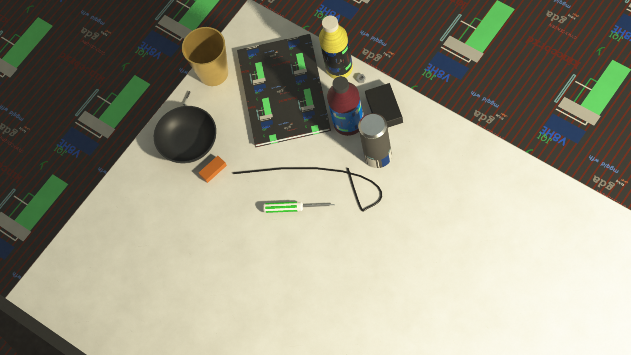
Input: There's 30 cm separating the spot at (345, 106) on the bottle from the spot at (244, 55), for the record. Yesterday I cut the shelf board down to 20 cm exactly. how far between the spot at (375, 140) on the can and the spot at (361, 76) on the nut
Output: 24 cm
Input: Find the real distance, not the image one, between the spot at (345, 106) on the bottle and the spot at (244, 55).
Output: 30 cm
